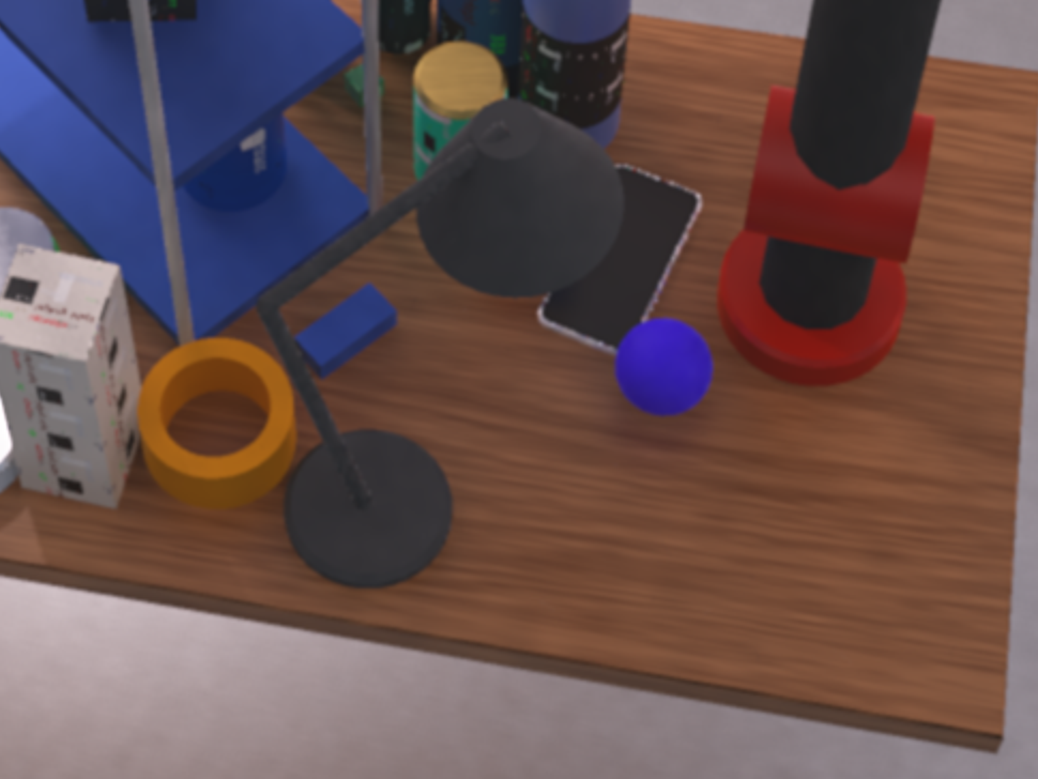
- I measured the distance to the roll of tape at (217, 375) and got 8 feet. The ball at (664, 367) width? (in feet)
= 0.3
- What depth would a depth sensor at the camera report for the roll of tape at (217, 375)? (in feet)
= 8
